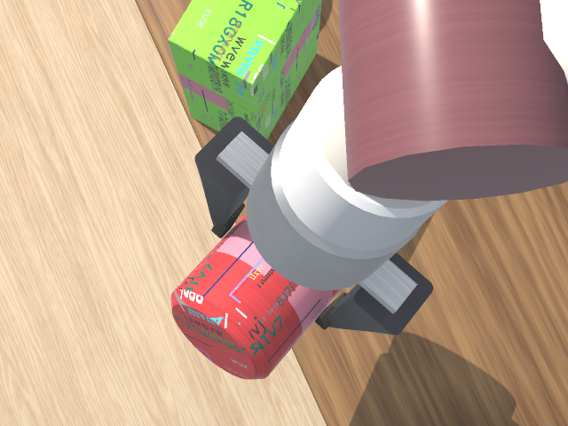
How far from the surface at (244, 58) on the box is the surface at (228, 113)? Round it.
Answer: 0.1 meters
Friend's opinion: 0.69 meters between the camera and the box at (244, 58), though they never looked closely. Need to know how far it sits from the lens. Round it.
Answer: Approximately 0.64 meters.
